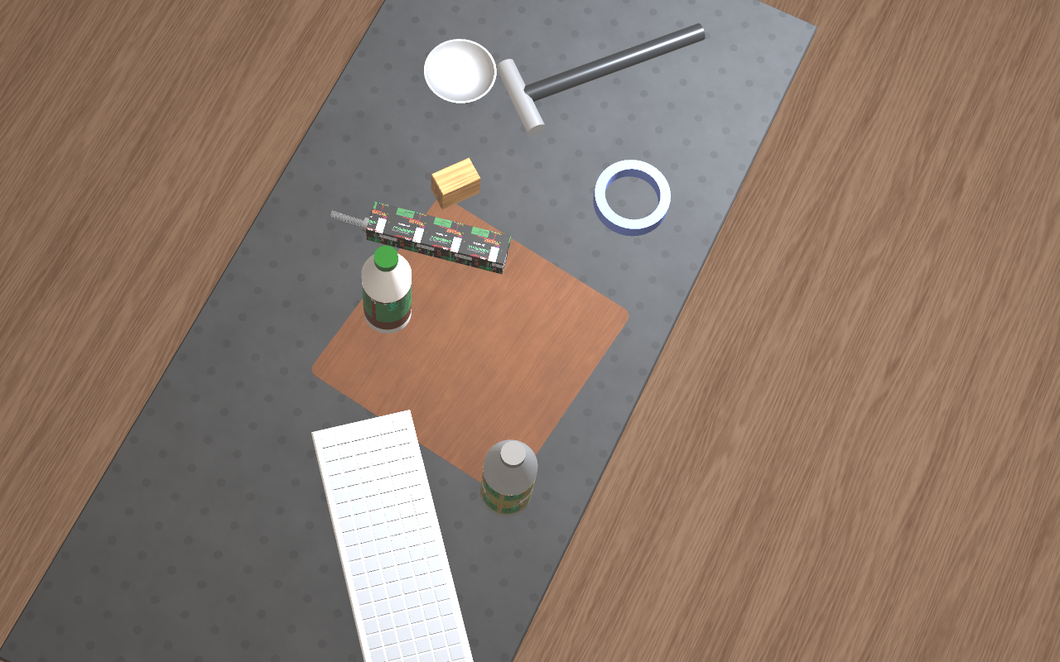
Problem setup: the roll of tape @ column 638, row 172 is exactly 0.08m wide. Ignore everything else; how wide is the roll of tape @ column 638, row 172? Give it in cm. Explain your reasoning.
True size = 8.0 cm (your figure)
No estimate is needed, so the answer is 8.0 cm.
